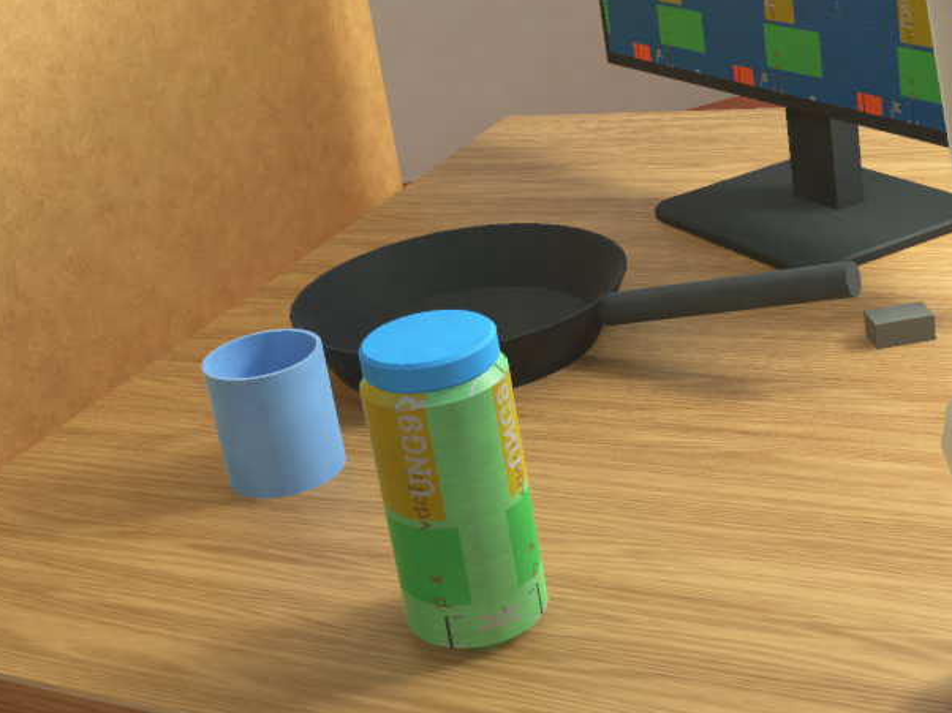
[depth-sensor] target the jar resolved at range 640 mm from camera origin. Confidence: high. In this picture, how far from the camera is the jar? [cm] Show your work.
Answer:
Depth = 64.0 cm (as stated)
No estimate is needed, so the answer is 64.0 cm.
